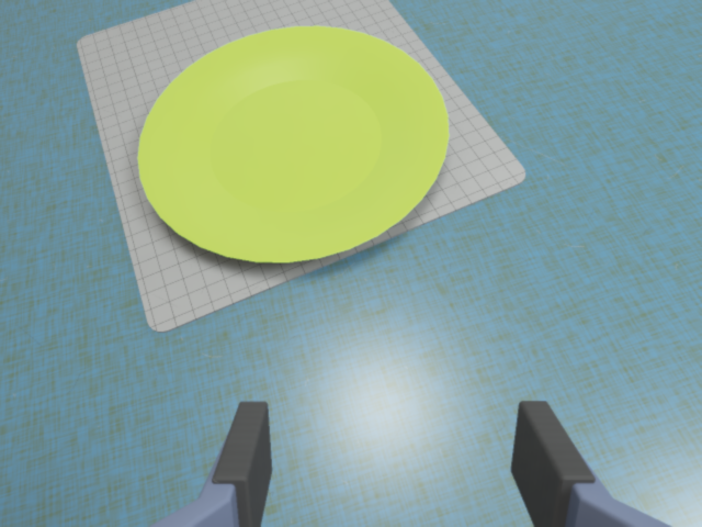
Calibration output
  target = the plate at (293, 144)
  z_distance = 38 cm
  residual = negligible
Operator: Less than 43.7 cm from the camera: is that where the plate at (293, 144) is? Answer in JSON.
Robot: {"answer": true}
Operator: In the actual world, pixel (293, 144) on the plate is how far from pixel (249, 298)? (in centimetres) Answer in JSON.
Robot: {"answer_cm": 12.8}
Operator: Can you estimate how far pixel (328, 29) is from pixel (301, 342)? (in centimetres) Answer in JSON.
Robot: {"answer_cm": 27}
